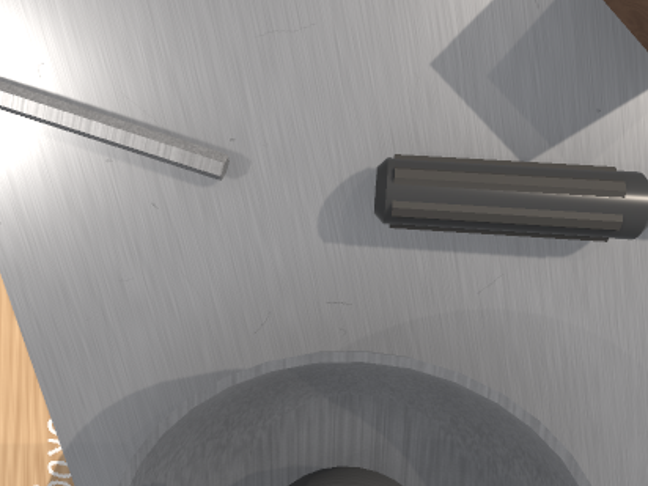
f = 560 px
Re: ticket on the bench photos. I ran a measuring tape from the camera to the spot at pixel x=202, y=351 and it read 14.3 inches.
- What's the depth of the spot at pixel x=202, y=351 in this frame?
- 14.3 inches
